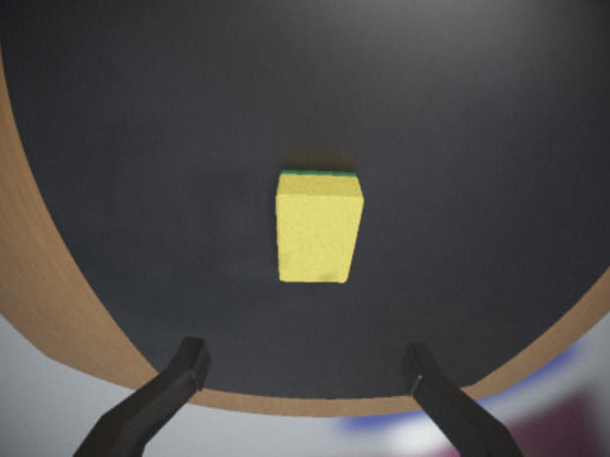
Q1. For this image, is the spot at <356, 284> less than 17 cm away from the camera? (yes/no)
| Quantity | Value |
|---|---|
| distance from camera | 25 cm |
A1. no

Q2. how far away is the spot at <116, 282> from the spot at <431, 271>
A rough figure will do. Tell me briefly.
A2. 33 cm

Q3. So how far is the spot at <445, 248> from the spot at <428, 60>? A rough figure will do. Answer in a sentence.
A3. It comes to 15 cm.

